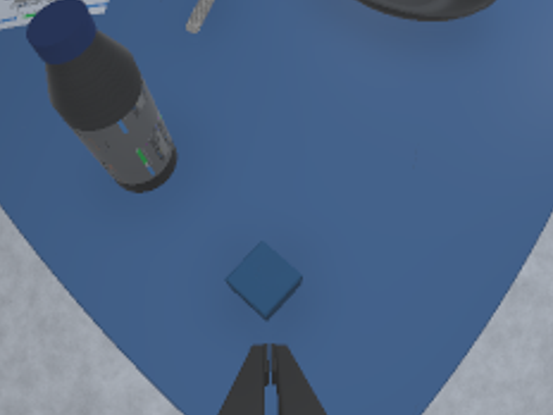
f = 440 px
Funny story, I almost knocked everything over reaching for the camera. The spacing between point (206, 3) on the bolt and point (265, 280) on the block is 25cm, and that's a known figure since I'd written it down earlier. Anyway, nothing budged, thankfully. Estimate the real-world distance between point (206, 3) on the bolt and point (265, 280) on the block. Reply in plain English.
25cm
